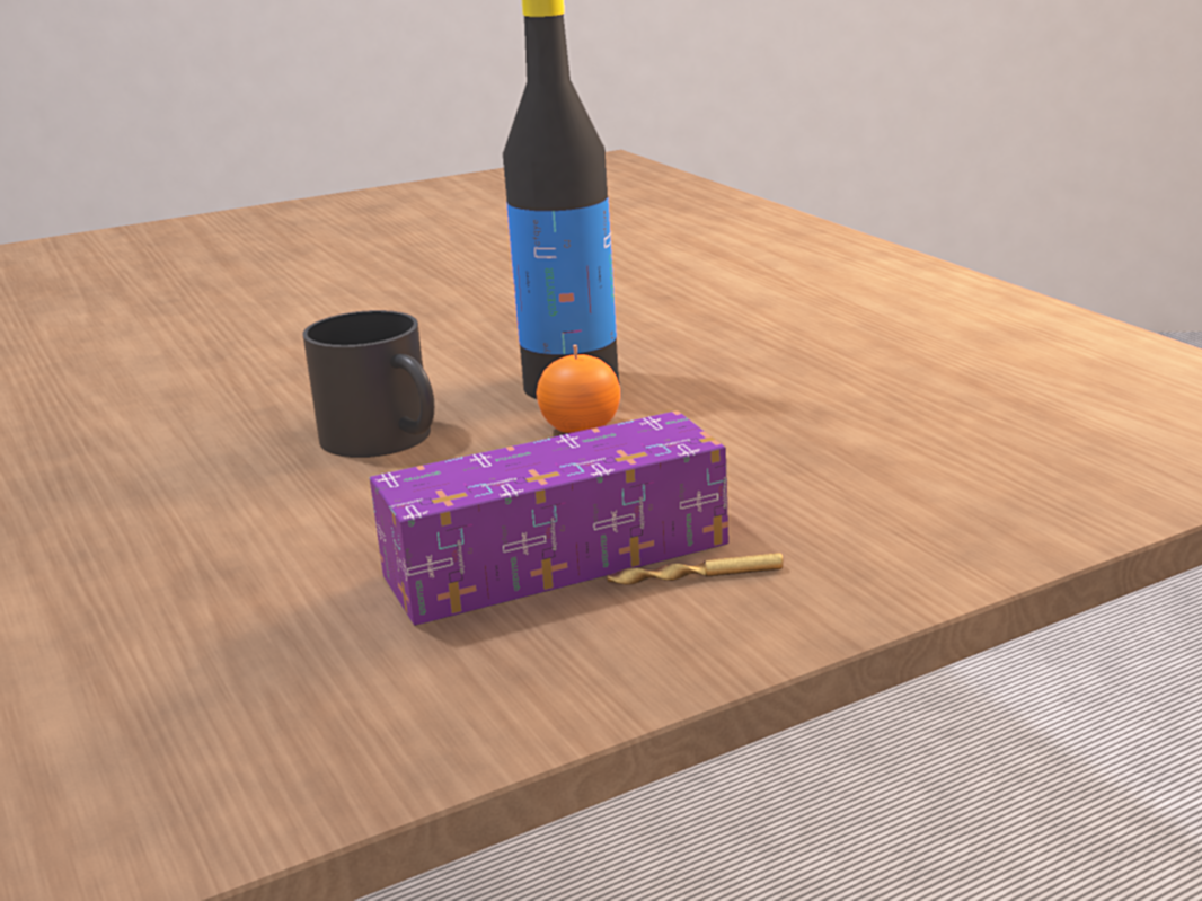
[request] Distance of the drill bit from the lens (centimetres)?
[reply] 83.9 centimetres
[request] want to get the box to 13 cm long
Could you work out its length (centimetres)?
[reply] 20.6 centimetres
